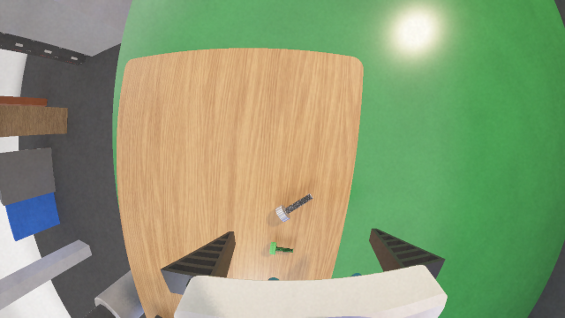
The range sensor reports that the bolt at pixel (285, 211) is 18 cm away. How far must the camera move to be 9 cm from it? 9 cm
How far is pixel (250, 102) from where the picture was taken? 18.3 cm
